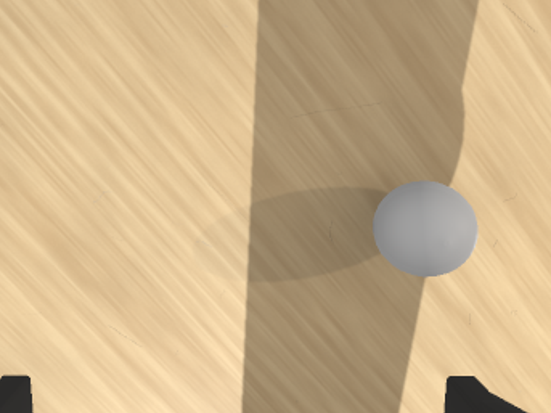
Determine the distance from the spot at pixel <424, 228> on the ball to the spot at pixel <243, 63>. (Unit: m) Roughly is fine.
0.1 m

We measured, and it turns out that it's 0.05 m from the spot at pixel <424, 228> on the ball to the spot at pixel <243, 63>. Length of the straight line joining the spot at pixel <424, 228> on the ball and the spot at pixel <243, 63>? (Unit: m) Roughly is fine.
0.05 m

